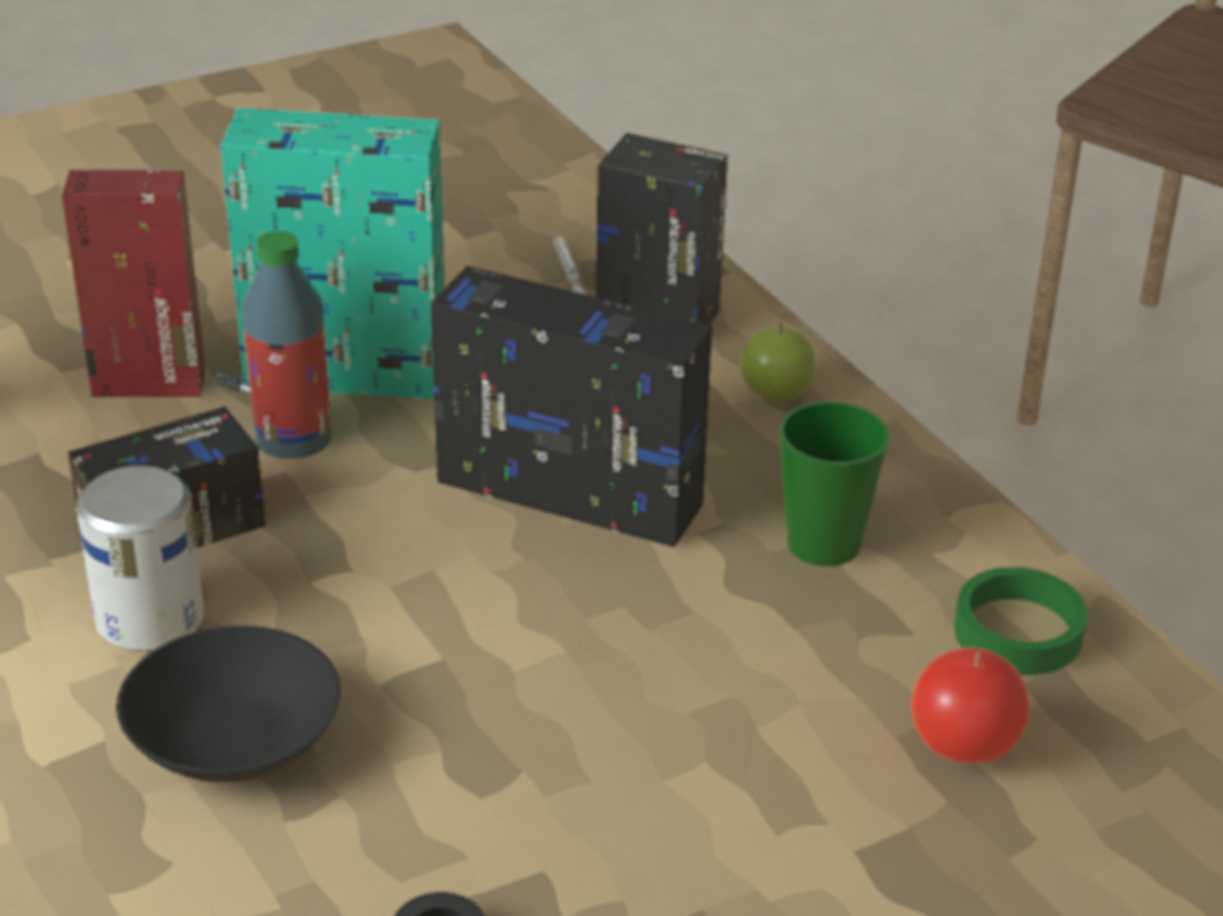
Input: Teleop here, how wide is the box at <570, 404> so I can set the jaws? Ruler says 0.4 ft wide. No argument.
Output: 0.4 ft
